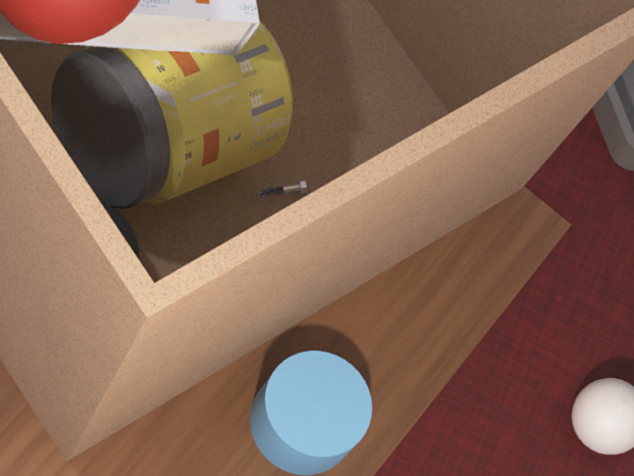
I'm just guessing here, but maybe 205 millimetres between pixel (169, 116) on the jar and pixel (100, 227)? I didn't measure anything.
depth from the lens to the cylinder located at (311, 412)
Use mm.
about 1185 millimetres
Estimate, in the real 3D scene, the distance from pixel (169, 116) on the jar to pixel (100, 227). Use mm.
about 172 millimetres
